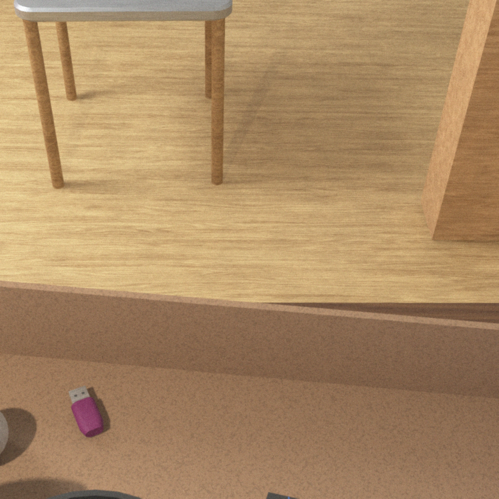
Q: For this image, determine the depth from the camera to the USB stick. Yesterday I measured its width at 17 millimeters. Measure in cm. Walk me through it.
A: True size = 1.7 cm (as stated)
Edge pixels: (74, 416), (97, 407)
Size in pixels = sqrt((97 - 74)^2 + (416 - 407)^2) = 25 px
Focal length: about 770 px
Distance from the camera = focal length * true size / size in pixels = 770 * 1.7 / 25 = 52.4 cm
